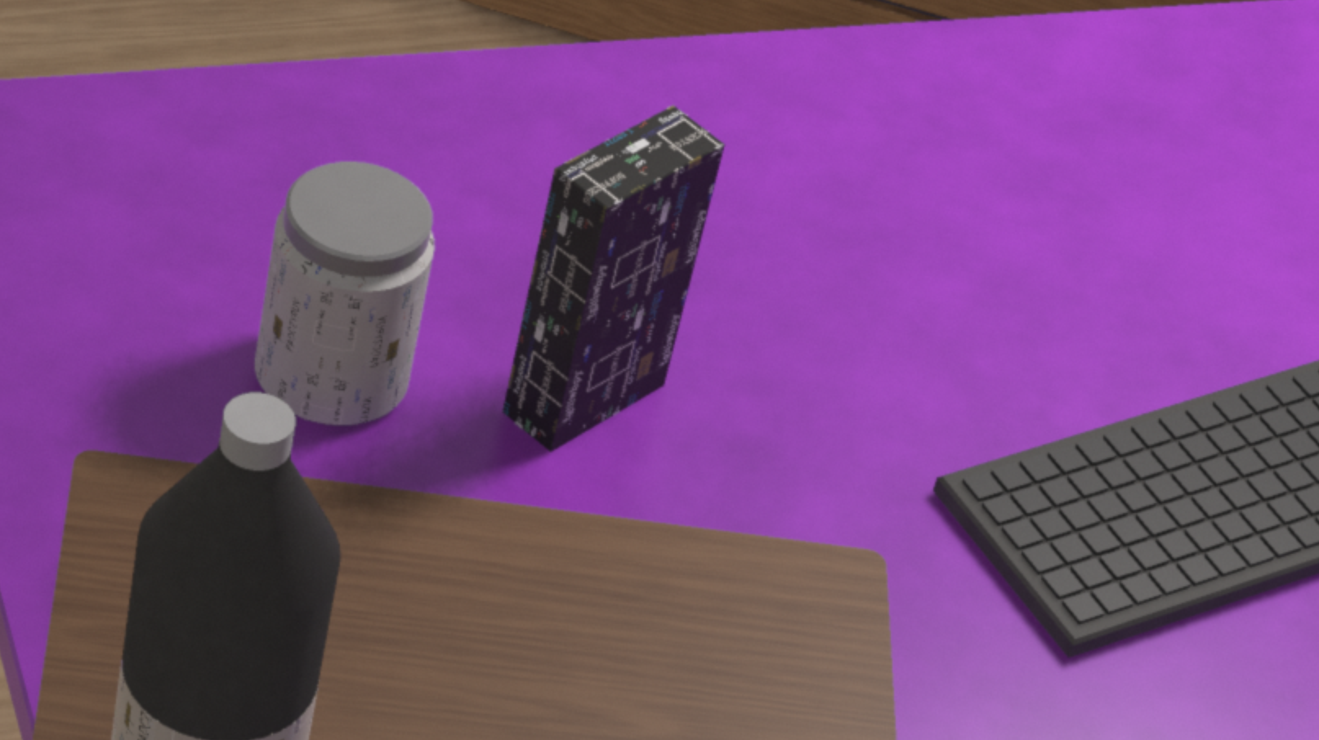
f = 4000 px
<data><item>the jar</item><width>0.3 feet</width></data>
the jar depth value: 7.6 feet
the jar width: 0.3 feet
